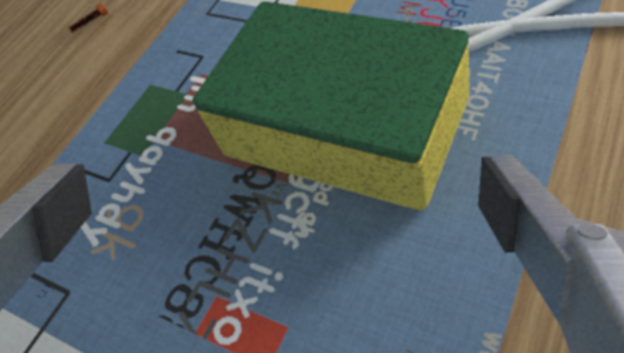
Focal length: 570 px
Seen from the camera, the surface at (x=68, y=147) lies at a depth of 29 centimeters.
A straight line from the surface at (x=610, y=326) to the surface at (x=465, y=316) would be 13 centimeters long.
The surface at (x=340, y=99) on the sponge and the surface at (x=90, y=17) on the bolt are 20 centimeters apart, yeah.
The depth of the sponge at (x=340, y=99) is 21 centimeters.
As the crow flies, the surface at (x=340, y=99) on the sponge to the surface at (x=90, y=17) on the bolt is 20 centimeters.
